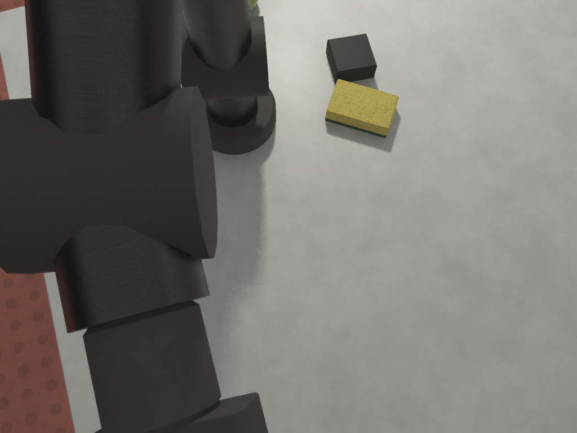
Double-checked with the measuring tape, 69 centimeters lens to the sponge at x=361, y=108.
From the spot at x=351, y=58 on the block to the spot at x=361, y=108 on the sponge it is 9 centimeters.
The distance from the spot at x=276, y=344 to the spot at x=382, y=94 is 39 centimeters.
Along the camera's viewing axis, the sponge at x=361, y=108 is 69 centimeters out.
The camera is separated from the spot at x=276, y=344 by 60 centimeters.
